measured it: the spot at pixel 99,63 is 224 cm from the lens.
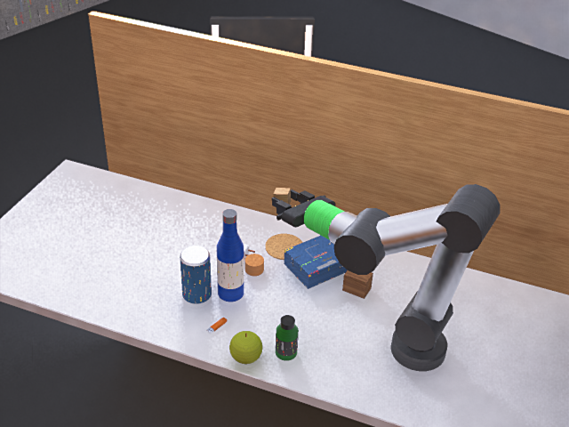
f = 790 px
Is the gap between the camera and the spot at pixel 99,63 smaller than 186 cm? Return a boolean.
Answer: false
